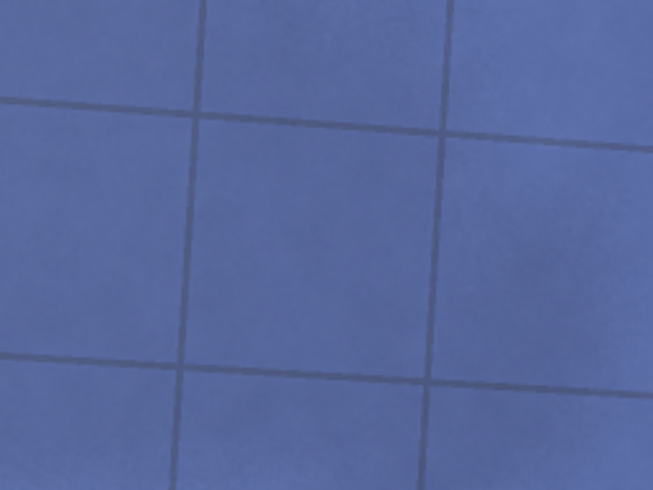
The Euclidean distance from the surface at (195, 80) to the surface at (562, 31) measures 5.1 cm.
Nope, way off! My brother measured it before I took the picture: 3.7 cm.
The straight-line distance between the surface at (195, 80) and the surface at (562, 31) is 3.7 cm.
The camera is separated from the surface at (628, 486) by 17 cm.
